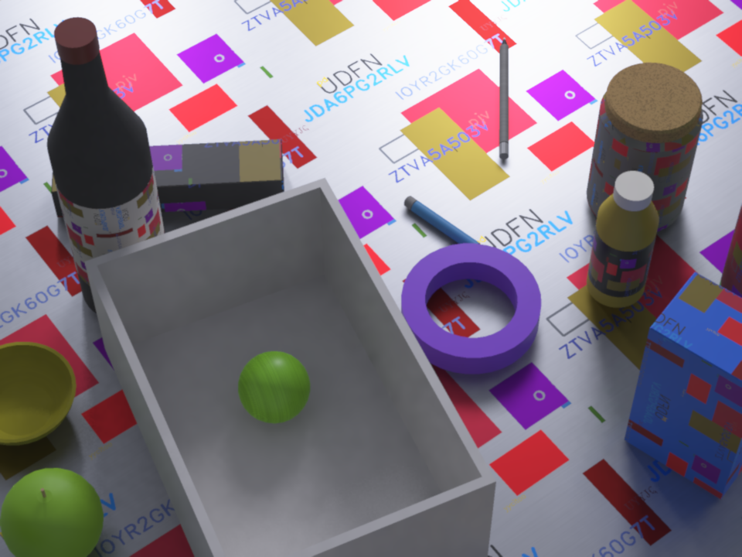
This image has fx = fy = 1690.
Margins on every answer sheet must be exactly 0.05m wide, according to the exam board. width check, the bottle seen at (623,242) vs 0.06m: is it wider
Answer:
No
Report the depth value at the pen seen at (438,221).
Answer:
1.45m
